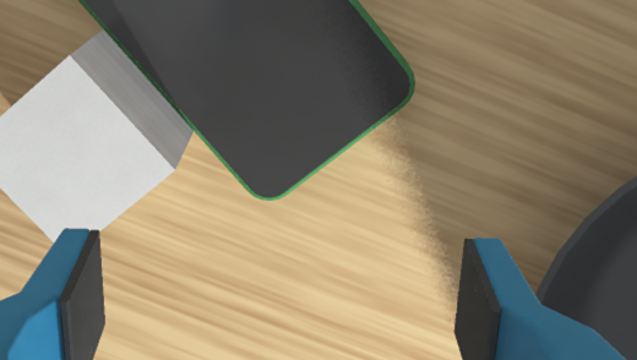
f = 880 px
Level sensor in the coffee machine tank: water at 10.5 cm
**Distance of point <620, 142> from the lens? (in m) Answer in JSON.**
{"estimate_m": 0.335}

